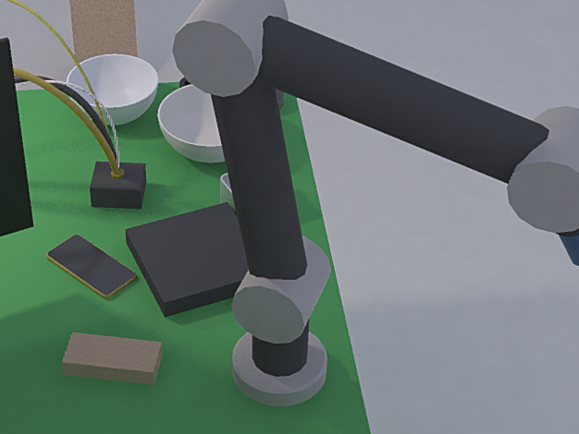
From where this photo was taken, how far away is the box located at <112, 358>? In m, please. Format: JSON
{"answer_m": 1.95}

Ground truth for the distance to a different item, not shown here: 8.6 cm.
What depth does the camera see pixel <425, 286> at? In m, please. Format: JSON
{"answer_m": 3.16}

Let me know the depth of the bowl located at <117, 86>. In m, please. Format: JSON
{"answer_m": 2.46}

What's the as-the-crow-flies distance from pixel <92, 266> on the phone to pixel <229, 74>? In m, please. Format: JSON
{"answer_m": 0.64}

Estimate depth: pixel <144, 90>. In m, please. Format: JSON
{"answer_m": 2.44}

